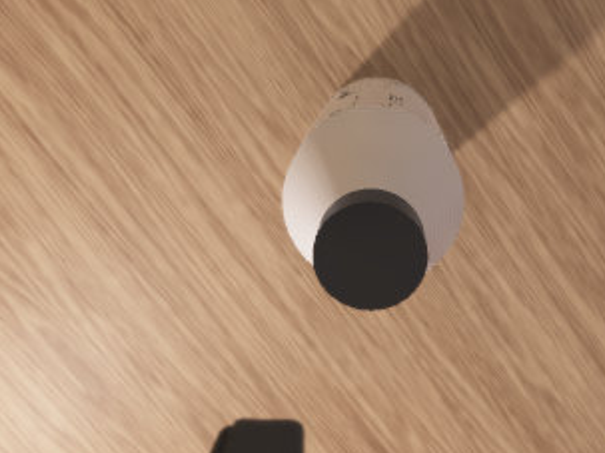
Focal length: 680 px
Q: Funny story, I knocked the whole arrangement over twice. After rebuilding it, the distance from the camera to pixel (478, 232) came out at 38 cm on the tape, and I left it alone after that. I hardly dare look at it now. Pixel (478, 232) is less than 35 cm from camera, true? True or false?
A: false
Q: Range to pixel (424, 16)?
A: 35 cm
